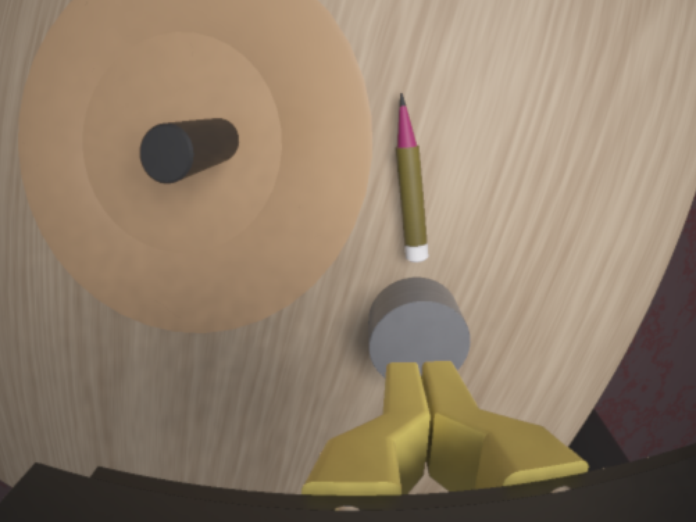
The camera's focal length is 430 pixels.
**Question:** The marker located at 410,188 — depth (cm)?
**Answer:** roughly 21 centimetres

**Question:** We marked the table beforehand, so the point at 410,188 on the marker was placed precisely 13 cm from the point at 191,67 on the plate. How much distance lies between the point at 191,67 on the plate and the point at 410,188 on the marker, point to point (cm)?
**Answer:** 13 centimetres

